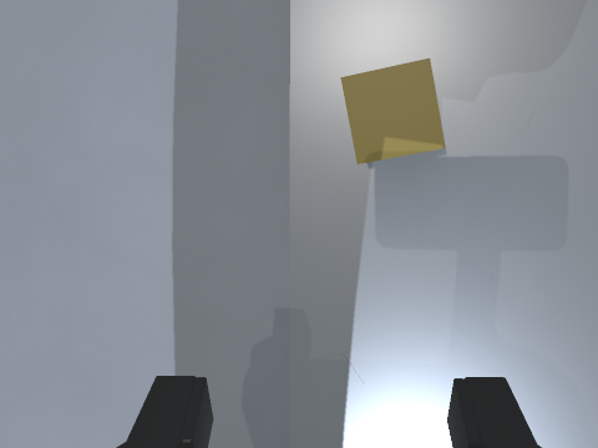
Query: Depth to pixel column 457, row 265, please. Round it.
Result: About 9 inches
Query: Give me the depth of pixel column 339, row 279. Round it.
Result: About 9 inches
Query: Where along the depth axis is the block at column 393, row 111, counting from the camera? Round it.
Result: About 7 inches
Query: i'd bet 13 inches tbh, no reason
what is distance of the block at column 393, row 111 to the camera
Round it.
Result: About 7 inches
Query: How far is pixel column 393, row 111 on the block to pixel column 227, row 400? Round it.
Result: About 6 inches
